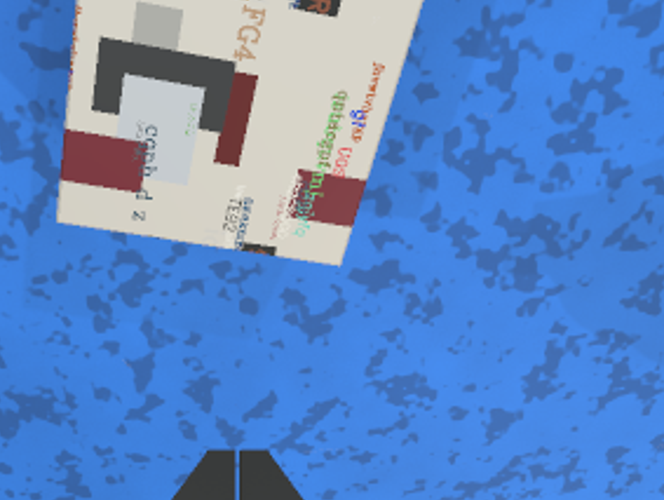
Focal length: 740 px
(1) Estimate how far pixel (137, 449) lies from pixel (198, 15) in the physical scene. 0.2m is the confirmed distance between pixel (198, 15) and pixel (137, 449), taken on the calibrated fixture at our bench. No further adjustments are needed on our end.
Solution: A straight line from pixel (198, 15) to pixel (137, 449) would be 0.2m long.
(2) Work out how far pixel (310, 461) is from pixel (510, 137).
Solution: The segment joining pixel (310, 461) and pixel (510, 137) has a length of 0.16m.
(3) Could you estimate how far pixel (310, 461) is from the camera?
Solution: Relative to the camera, pixel (310, 461) sits at a depth of 0.322m.
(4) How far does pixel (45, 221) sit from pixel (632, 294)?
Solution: The segment joining pixel (632, 294) and pixel (45, 221) has a length of 0.22m.
